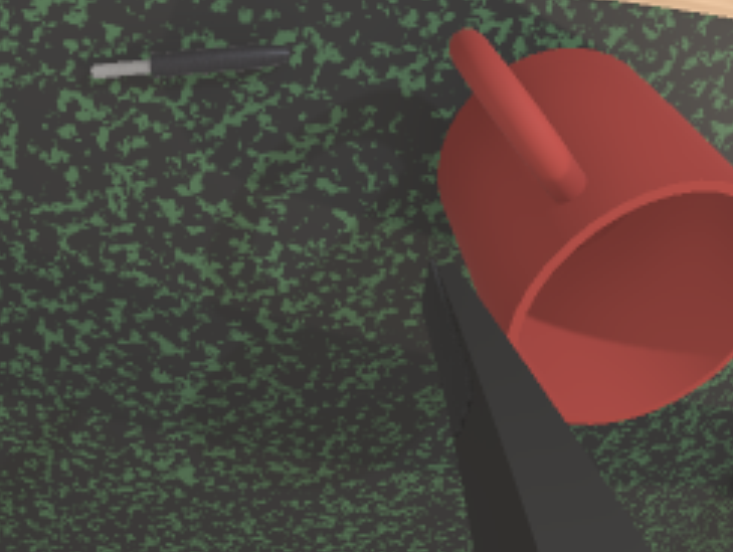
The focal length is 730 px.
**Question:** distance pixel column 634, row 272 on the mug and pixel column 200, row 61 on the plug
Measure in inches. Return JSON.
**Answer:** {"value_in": 6.2}

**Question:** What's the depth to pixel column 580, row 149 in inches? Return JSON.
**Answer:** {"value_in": 6.8}

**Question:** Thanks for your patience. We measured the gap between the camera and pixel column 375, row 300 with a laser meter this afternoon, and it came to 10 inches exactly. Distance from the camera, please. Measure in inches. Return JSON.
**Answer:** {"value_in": 10}

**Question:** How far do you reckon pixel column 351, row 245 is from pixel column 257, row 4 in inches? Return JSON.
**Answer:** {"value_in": 3.4}

